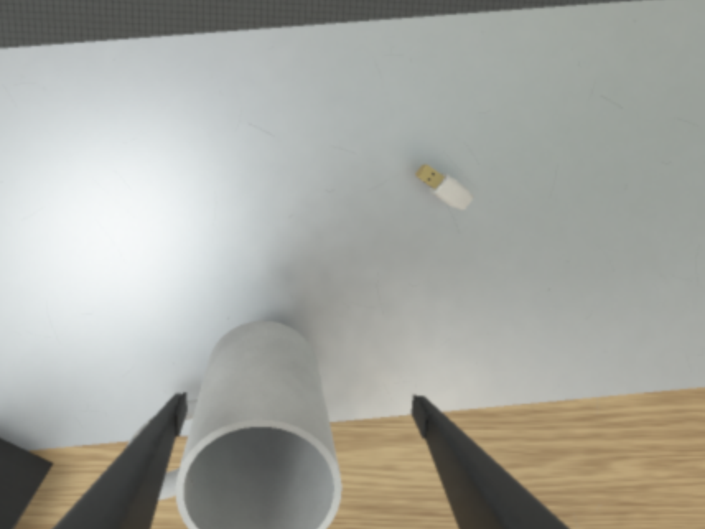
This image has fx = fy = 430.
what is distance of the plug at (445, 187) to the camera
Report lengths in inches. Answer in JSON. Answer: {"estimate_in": 9.2}
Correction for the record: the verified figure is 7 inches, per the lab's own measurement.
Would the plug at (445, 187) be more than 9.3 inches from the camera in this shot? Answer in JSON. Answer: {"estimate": false}
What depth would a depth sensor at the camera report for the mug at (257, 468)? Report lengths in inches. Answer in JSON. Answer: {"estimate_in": 6.9}
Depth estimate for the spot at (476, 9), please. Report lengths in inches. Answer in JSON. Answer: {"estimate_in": 31.5}
